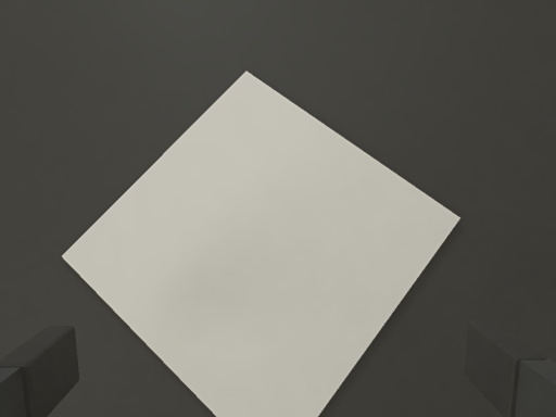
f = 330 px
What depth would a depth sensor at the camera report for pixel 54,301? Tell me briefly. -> Close to 122 mm.
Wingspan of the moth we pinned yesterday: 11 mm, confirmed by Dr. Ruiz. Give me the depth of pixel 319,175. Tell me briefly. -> Looks like 129 mm.
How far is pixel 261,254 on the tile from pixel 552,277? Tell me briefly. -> About 103 mm apart.
